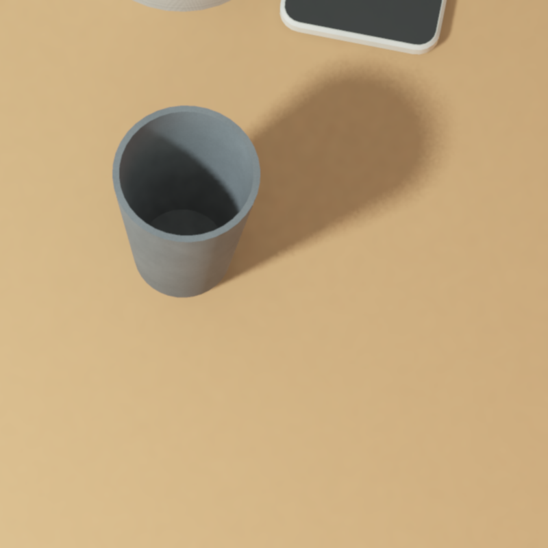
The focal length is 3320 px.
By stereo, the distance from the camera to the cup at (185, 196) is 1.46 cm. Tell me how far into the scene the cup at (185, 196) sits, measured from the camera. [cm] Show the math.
1.46 cm can't be right, so I'll go by the picture.
Real size ≈ 6.3 cm
Edge pixels: (112, 172), (245, 224)
Size in pixels = √((245 - 112)² + (224 - 172)²) = 143 px
Distance = focal length × real size / size in pixels = 3320 × 6.3 / 143 = 146.3 cm
